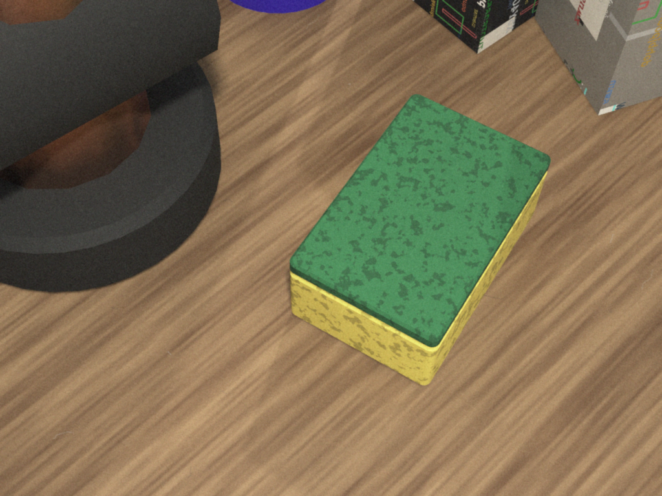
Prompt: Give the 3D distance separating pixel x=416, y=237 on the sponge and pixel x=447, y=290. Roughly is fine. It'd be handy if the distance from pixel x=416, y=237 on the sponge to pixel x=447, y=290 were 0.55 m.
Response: I'd say 0.02 m.

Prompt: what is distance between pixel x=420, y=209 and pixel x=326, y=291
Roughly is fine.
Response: Roughly 0.04 m.

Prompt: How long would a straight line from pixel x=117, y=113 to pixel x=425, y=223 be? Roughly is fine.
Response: Somewhere around 0.11 m.

